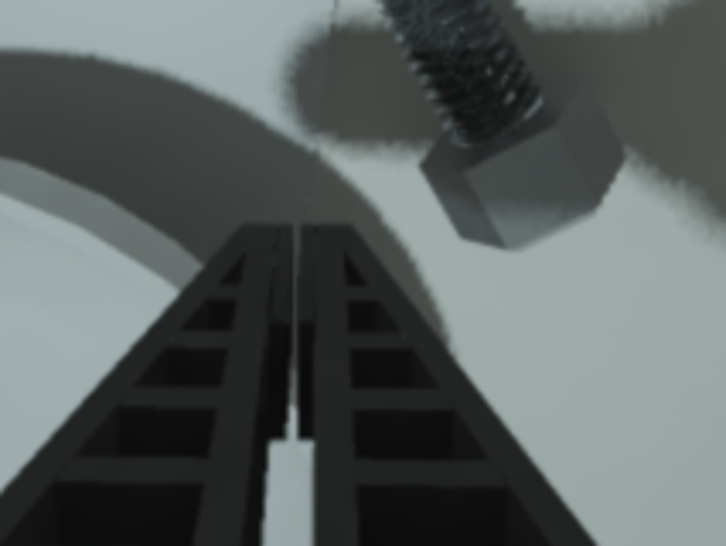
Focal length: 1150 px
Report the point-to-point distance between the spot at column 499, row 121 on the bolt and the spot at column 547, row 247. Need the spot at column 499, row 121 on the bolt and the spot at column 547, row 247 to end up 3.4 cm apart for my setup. 4.7 cm.
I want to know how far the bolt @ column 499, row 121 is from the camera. 21.3 cm.
